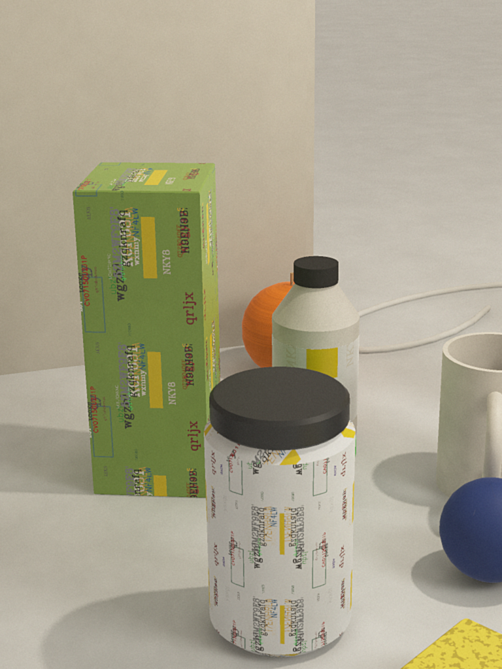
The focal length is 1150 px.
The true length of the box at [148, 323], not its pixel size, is 20.8 cm.
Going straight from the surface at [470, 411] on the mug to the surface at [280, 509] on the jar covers 19.6 cm.
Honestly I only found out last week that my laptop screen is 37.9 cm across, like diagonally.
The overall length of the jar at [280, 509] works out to 14.3 cm.
